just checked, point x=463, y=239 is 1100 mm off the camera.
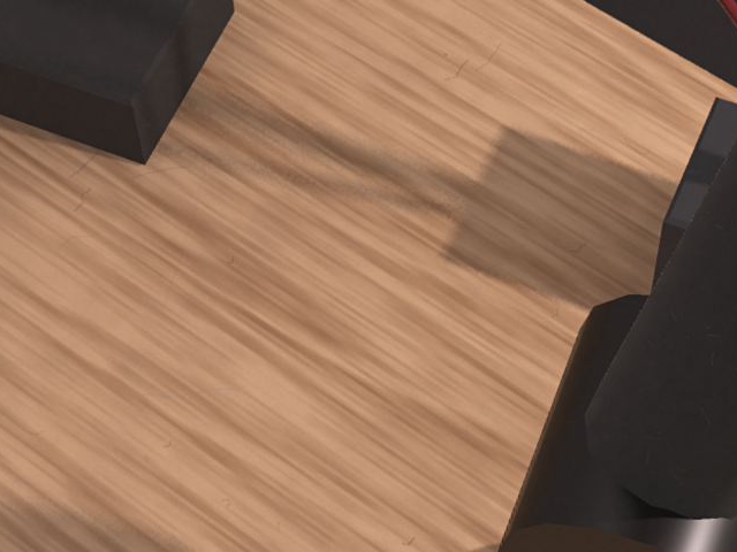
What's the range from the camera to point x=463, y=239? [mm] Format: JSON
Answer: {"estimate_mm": 1100}
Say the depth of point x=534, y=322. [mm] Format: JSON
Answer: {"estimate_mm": 1073}
